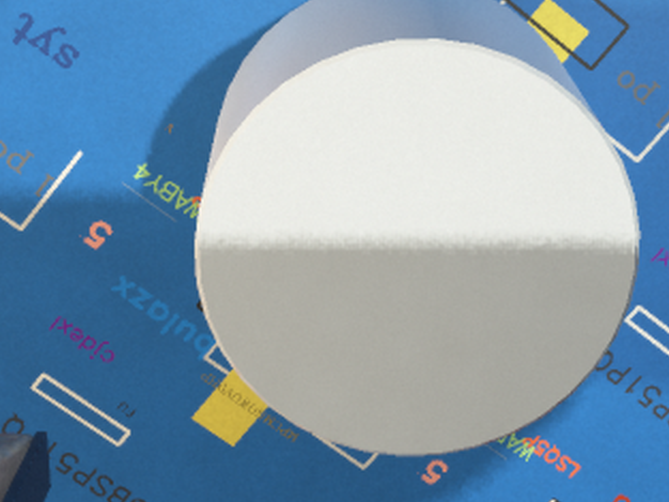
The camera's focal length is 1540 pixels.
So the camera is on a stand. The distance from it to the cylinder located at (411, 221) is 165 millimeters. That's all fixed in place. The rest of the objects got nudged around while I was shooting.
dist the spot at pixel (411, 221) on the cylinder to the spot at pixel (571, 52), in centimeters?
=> 4.4
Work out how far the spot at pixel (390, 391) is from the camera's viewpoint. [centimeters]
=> 17.2
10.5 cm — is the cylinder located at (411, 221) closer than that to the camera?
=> No.
